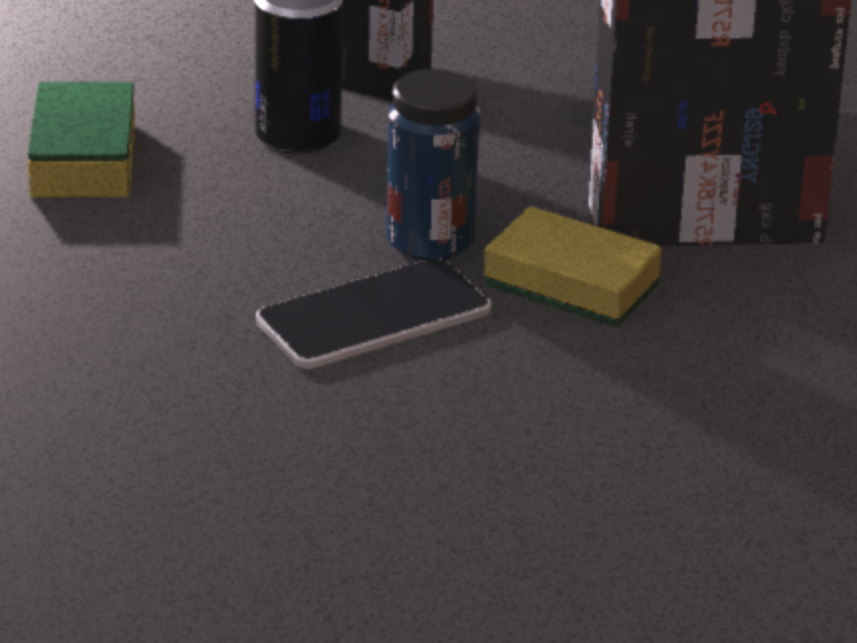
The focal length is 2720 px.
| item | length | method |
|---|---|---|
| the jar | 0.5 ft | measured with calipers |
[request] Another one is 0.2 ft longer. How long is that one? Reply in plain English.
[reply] That comes to 0.7 ft.
